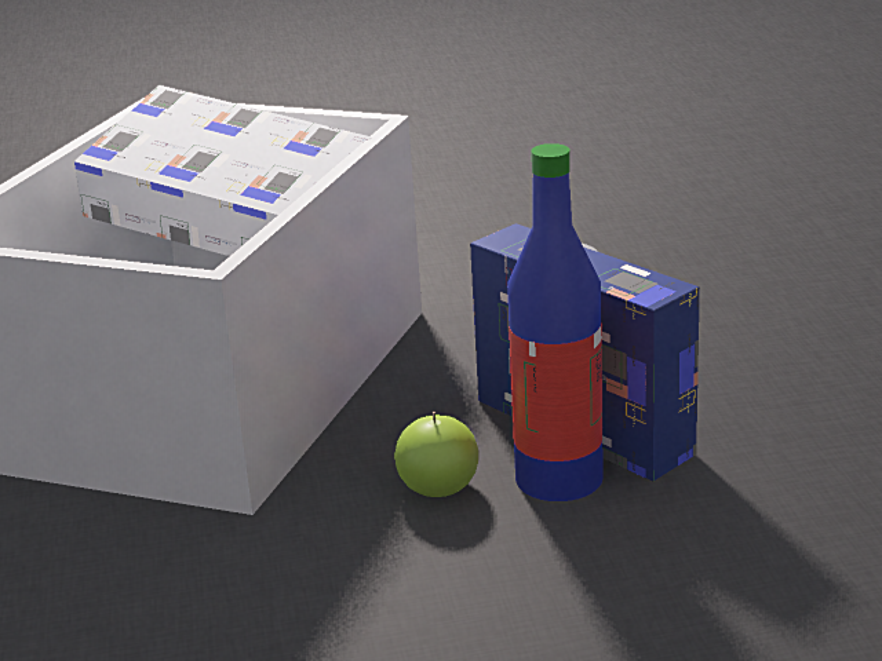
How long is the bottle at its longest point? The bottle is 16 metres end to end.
16 metres can't be right. It looks like about 0.31 metres.
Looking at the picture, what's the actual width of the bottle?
Approx. 0.07 metres.
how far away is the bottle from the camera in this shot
Approx. 1.23 metres.
